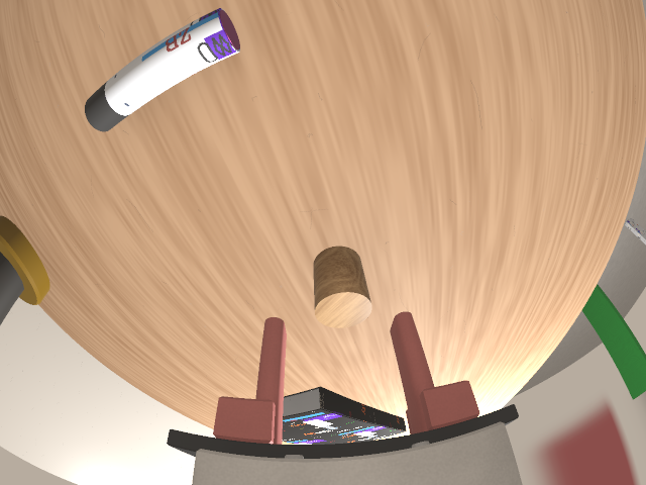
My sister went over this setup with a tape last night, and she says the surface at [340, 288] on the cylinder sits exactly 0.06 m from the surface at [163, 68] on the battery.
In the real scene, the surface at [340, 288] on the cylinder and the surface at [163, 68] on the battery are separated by 0.06 m, point to point.
